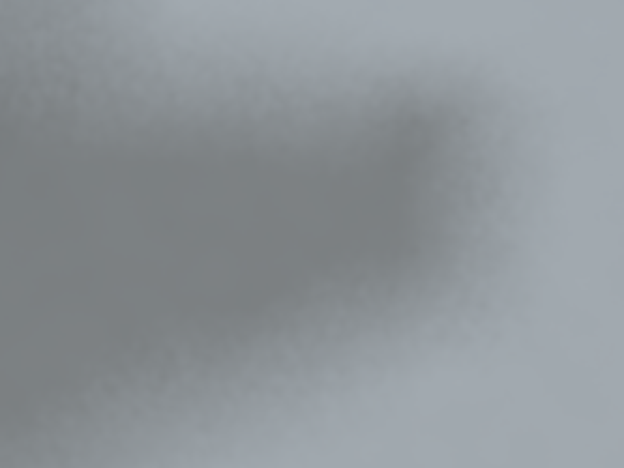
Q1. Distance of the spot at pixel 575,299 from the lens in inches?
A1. 8.8in

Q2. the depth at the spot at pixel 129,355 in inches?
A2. 9.1in

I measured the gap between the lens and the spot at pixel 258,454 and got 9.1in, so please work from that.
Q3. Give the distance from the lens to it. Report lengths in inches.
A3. 9.1in

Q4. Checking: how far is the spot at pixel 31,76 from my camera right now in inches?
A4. 7.8in

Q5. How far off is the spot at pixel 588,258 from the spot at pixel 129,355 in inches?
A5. 3in

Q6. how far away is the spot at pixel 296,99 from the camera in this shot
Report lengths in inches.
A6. 7.8in

